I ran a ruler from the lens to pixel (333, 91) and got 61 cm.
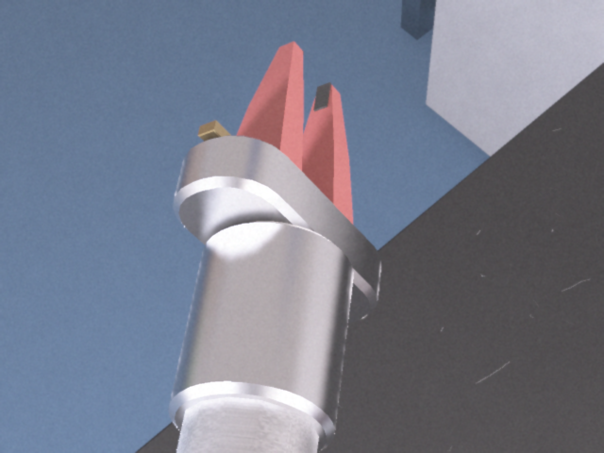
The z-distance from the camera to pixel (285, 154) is 52.8 cm.
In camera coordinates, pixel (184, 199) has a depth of 50 cm.
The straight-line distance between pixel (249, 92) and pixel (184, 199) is 164.2 cm.
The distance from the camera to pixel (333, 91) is 61 cm.
